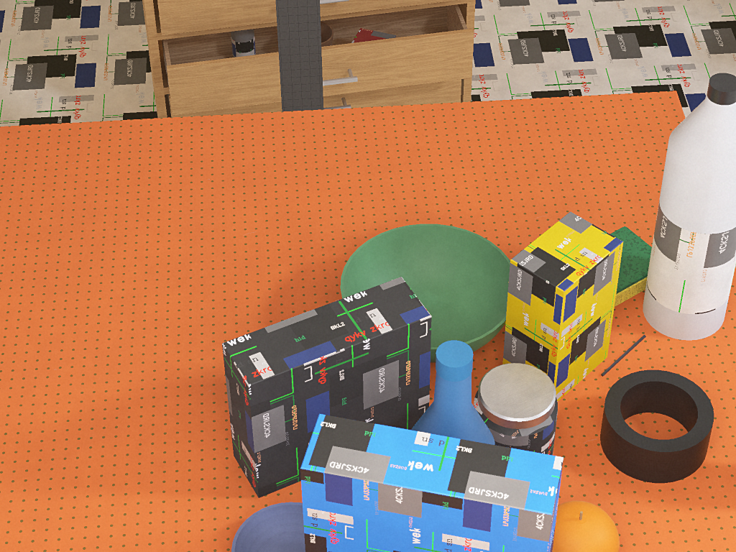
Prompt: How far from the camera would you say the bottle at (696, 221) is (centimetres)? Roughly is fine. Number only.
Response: 162

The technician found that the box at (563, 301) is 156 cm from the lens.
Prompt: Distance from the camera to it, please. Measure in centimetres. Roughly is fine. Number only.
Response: 156

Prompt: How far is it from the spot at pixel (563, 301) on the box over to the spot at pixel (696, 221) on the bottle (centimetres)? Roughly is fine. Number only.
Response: 17

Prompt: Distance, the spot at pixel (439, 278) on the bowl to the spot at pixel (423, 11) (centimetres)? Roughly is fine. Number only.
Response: 169

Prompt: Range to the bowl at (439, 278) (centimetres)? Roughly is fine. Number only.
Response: 178

